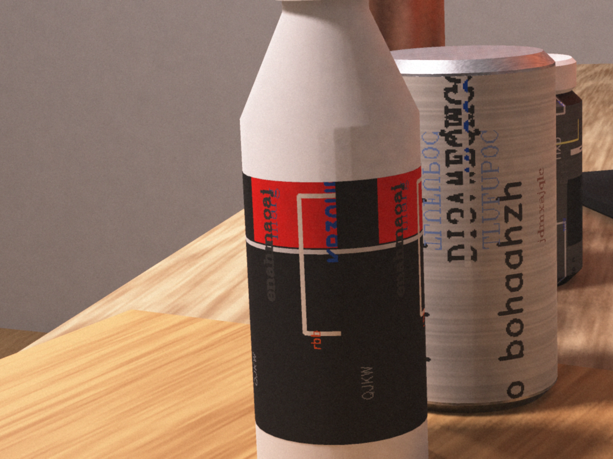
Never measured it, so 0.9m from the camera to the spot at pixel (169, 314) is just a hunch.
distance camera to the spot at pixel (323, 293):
0.418m
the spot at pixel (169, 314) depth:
0.648m
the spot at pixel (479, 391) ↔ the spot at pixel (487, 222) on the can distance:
0.059m
